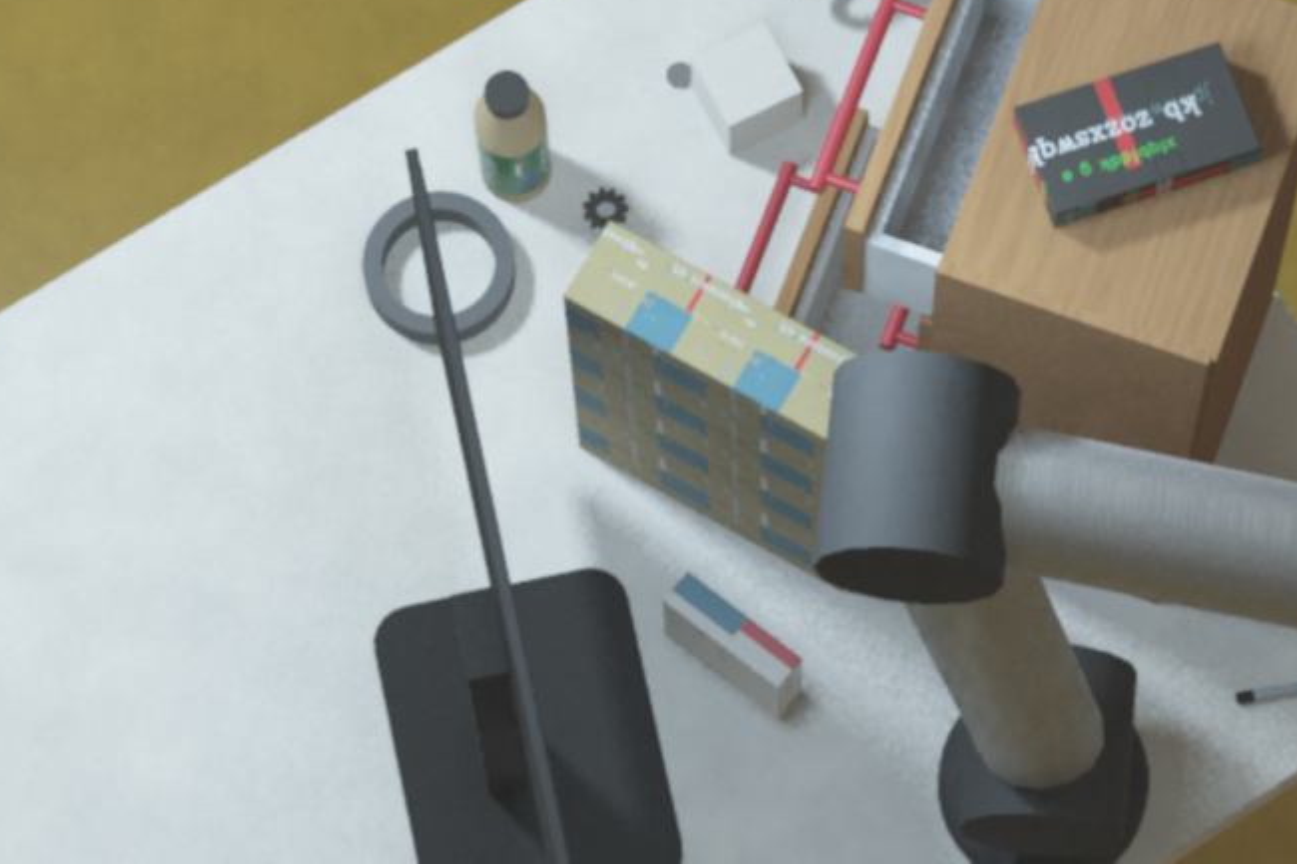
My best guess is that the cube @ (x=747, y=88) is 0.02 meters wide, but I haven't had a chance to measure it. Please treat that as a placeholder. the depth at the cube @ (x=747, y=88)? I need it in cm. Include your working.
Actual size ~ 6.3 cm
Endpoints: (705, 109), (789, 67)
Size in pixels = sqrt((789 - 705)**2 + (109 - 67)**2) = 94 px
Focal length ~ 5760 px
Depth = focal length * actual size / size in pixels = 5760 * 6.3 / 94 = 386.0 cm
